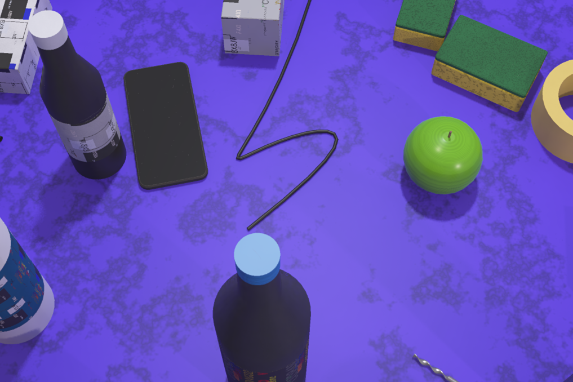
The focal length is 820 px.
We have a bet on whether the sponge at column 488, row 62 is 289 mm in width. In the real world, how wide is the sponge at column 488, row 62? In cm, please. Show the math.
Depth ≈ 92.8 cm
Edges: (443, 42), (533, 82)
Span in the image = √((533 − 443)² + (82 − 42)²) = 98 px
Actual span = depth × span in the image / focal length = 92.8 × 98 / 820 = 11.1 cm
